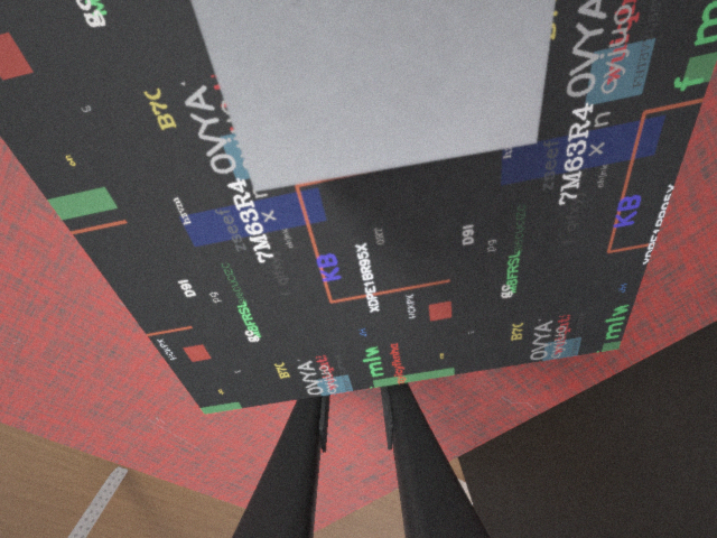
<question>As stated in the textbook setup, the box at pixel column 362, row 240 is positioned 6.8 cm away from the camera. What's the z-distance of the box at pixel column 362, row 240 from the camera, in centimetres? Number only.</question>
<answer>6.8</answer>
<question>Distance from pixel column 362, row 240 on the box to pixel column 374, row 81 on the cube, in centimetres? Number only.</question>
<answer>4.3</answer>
